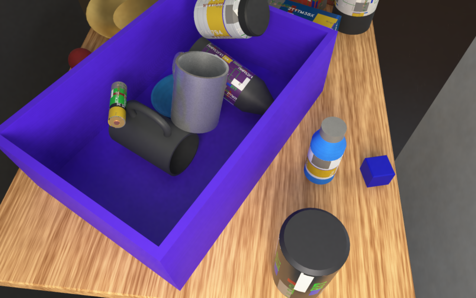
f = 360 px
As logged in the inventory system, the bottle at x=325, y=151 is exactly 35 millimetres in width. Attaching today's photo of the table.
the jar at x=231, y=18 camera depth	406 millimetres
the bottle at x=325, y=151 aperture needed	35 millimetres
